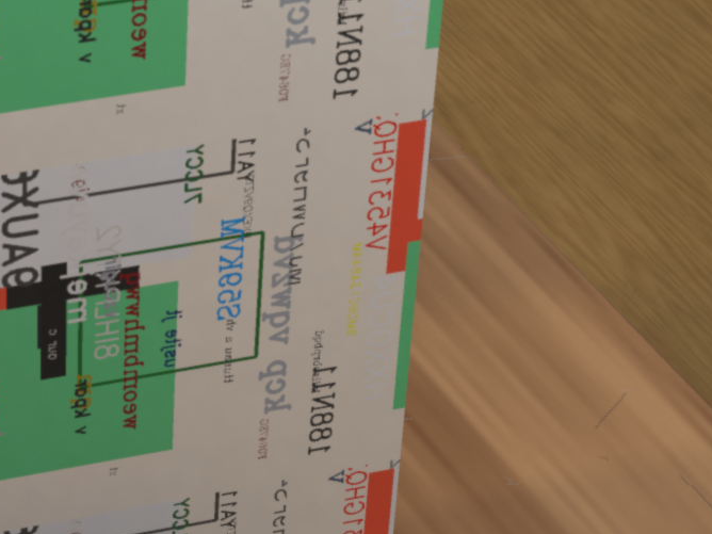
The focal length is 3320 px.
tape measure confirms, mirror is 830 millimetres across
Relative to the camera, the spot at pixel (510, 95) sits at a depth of 2221 millimetres.
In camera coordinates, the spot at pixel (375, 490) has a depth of 478 millimetres.
